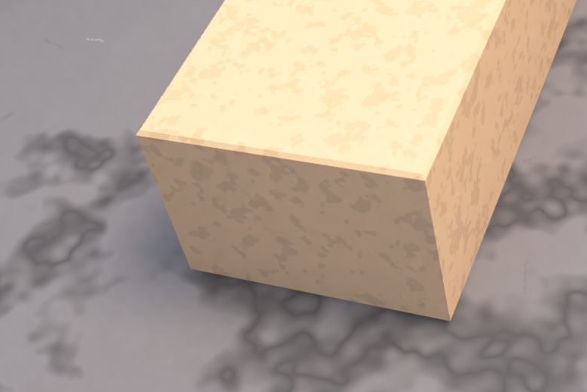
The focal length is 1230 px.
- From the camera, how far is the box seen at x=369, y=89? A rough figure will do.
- About 23cm.
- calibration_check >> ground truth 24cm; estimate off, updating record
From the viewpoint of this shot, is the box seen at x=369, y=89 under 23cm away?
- No.
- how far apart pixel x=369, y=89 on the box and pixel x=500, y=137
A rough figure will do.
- About 4cm.
